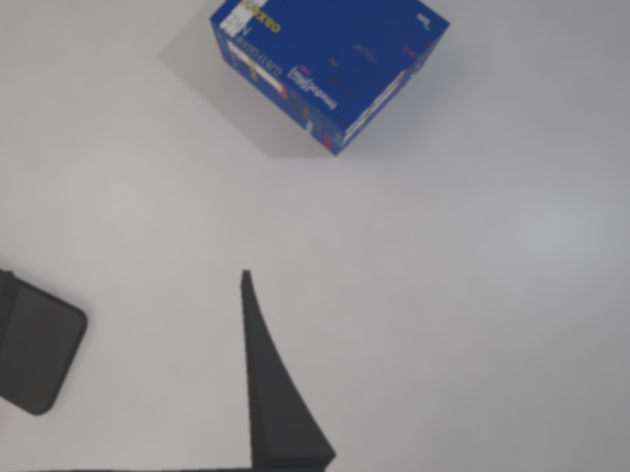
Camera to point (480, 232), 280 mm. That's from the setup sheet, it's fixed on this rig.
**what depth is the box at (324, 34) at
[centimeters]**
22.9 centimetres

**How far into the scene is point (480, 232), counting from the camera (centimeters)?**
28 centimetres

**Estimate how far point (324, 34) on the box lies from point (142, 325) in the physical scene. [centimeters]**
20.9 centimetres

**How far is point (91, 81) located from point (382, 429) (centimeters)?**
30 centimetres

